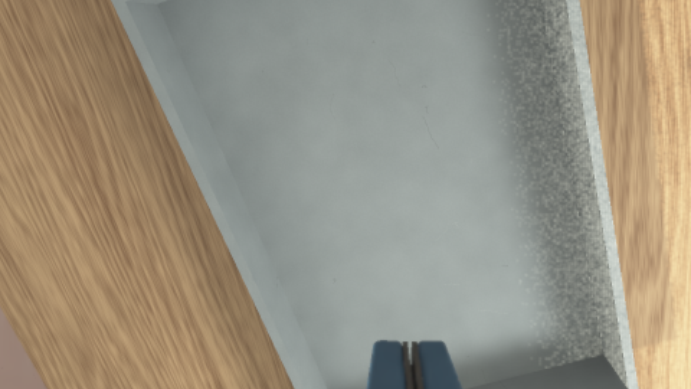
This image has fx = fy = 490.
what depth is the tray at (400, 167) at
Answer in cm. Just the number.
24.4
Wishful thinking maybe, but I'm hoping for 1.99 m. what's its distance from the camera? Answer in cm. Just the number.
24.4
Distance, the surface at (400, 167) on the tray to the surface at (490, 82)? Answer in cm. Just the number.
5.8
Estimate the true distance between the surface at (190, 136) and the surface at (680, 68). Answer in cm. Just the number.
22.6
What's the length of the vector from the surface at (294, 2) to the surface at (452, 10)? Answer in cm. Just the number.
7
